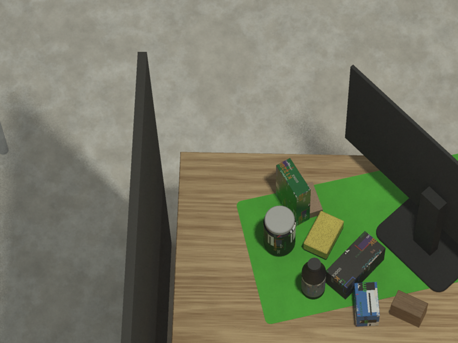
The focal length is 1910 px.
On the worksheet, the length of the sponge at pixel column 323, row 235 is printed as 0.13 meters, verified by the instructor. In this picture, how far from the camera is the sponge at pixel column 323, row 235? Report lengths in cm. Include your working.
True size ≈ 13.0 cm, as given
Edge pixels: (313, 254), (333, 216)
Apparent size = sqrt((333 - 313)^2 + (254 - 216)^2) = 43 px
Depth = focal length * true size / apparent size = 1910 * 13.0 / 43 = 577.4 cm
